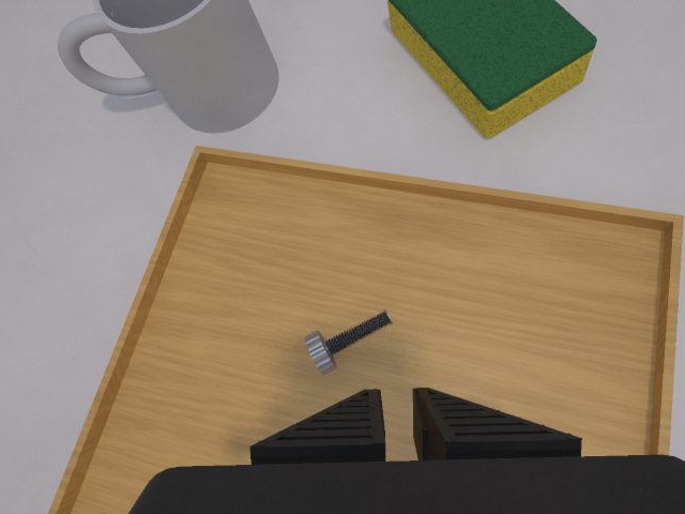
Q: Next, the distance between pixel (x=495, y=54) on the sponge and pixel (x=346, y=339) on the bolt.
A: 15.6 cm
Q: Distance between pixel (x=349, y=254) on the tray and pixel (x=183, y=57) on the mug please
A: 12.3 cm
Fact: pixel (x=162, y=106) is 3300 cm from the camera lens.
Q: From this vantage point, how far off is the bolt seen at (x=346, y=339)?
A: 23.3 cm
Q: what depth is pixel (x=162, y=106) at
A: That 3300 cm doesn't fit this picture. I'd estimate 32.3 cm.
